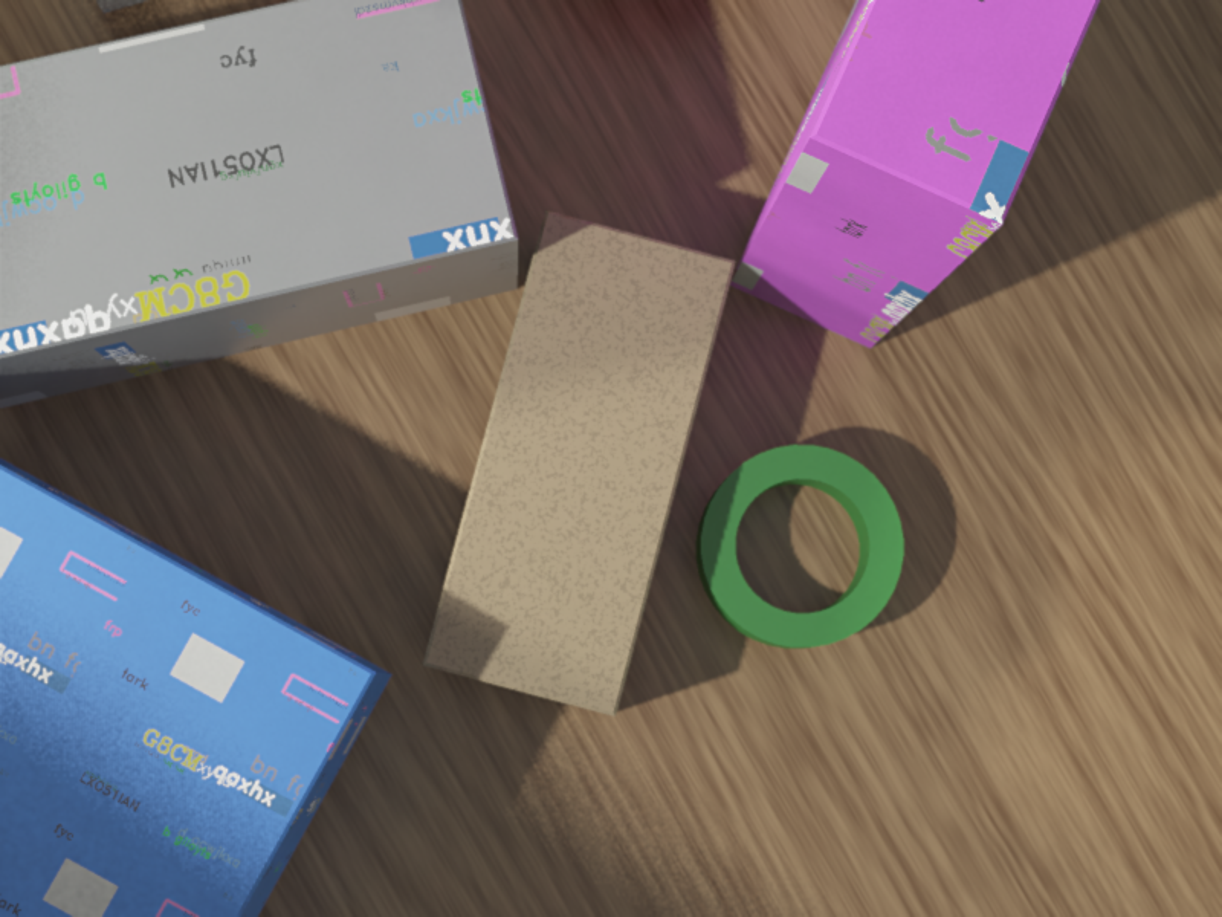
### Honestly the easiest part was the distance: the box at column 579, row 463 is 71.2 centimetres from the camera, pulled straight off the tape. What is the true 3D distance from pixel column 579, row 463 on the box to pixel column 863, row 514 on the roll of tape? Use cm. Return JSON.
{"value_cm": 8.3}

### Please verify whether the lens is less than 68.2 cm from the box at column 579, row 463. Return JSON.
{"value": false}

